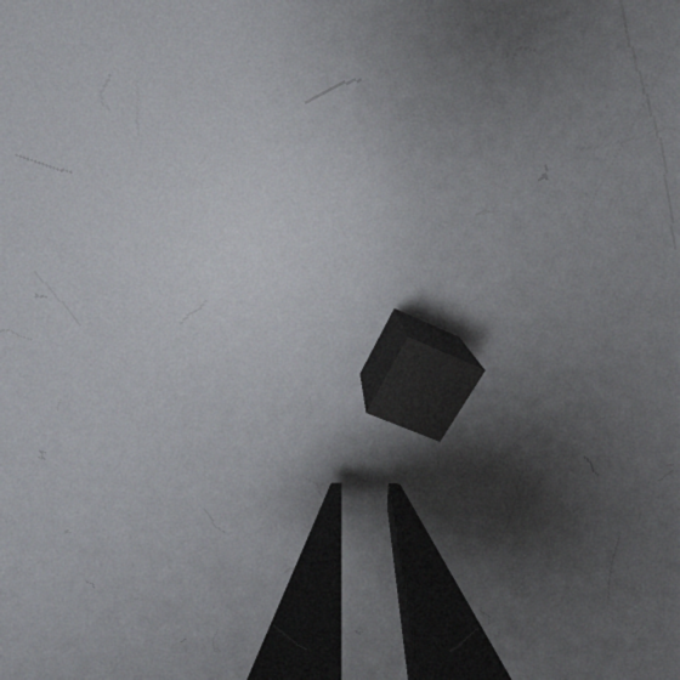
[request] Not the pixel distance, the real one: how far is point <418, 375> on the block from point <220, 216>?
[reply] 0.079 m.
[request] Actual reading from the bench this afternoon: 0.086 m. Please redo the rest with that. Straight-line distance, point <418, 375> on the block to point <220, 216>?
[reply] 0.086 m.
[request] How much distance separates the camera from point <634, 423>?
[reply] 0.185 m.
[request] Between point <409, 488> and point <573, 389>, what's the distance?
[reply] 0.081 m.
